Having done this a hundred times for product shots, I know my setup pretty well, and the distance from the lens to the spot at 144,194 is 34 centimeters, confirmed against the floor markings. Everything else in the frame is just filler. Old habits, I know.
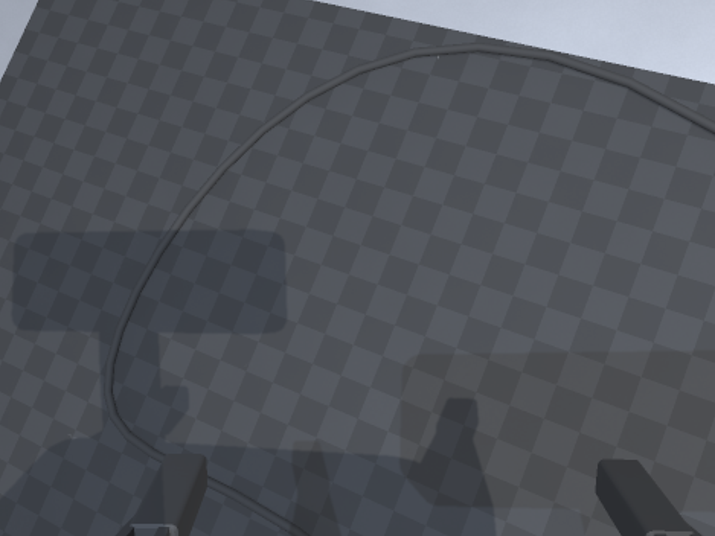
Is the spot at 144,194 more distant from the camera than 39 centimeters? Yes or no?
No.
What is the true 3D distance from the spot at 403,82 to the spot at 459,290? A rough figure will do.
9 centimeters.
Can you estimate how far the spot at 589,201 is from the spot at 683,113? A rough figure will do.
4 centimeters.
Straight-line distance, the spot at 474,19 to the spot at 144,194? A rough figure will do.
16 centimeters.
